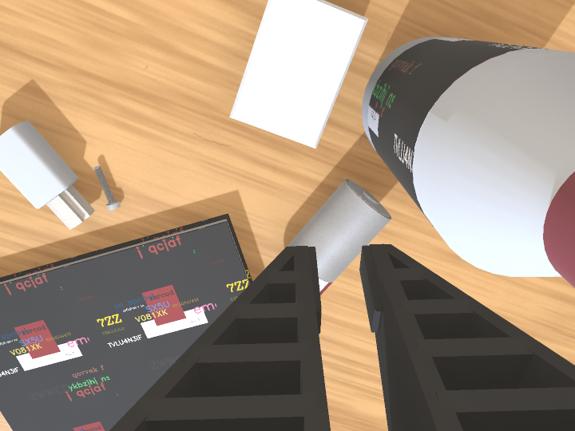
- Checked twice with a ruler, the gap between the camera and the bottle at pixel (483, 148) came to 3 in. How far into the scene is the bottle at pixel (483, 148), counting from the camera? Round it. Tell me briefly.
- According to the information above, 3 in.
